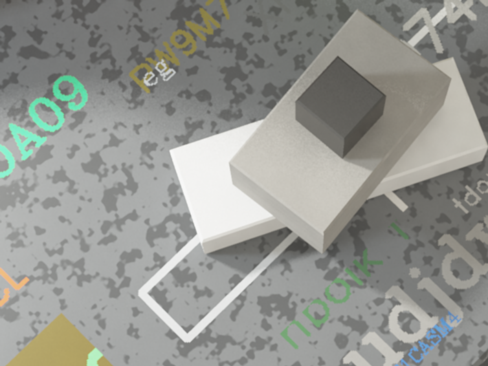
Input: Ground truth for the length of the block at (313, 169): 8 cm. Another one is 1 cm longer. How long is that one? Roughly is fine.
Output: 9 cm
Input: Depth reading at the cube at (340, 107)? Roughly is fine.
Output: 49 cm
